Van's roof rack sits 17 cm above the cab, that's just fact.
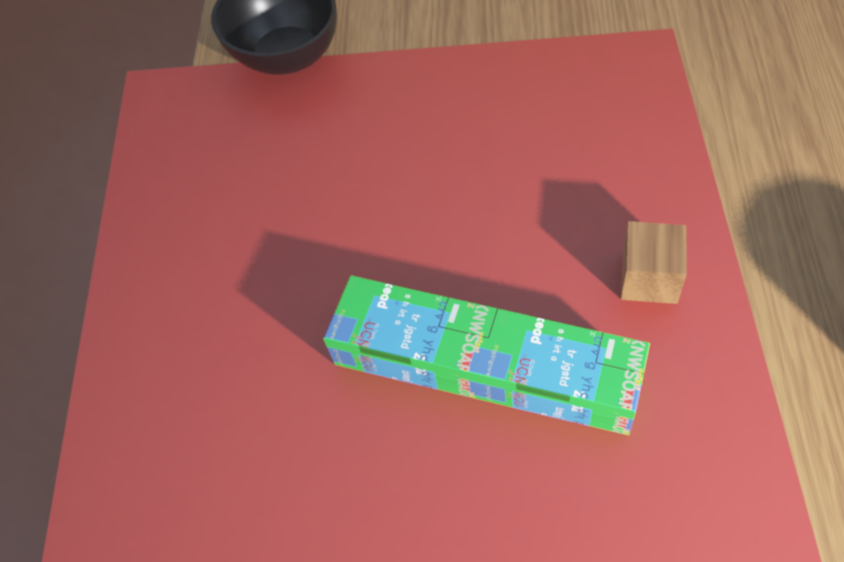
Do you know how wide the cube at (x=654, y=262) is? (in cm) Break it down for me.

Distance: about 52.1 cm
Edge pixels: (623, 260), (686, 264)
Size in pixels = sqrt((686 - 623)^2 + (264 - 260)^2) = 63 px
Focal length: about 850 px
Actual size = distance * size in pixels / focal length = 52.1 * 63 / 850 = 3.9 cm
